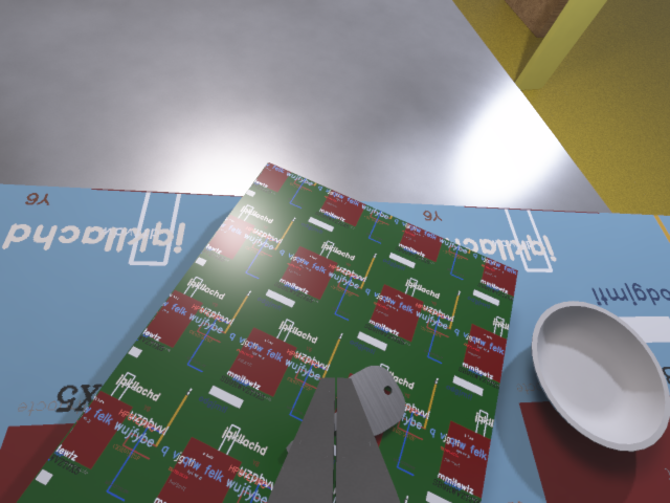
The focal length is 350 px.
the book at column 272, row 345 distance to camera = 16.7 centimeters
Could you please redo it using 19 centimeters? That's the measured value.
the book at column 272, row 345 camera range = 19 centimeters
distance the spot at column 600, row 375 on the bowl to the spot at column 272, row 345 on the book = 21.8 centimeters
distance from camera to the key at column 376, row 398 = 18.1 centimeters
